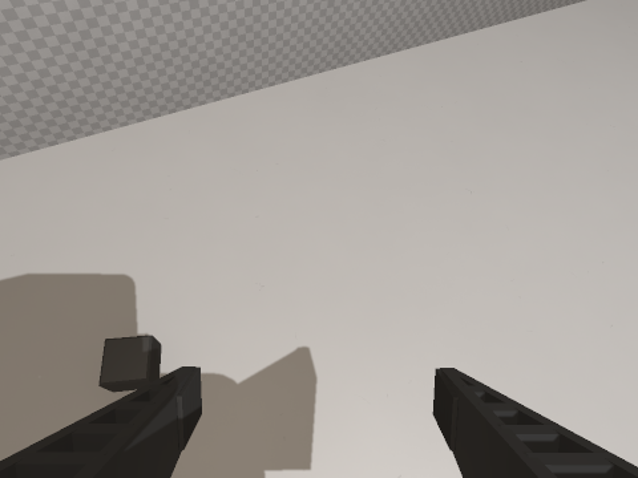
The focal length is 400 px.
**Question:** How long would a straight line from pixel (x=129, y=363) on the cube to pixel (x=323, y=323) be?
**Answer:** ~9.5 centimeters

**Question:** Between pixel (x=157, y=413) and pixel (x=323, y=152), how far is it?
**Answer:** ~21.6 centimeters

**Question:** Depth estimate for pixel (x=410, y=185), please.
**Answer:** ~27 centimeters

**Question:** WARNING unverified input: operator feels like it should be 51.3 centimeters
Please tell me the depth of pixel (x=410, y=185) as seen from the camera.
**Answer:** ~27 centimeters

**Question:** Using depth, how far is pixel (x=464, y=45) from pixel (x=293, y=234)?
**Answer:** ~25.1 centimeters

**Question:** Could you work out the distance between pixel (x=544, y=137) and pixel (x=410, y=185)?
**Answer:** ~12.7 centimeters

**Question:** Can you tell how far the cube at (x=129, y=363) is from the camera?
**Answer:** ~17.7 centimeters

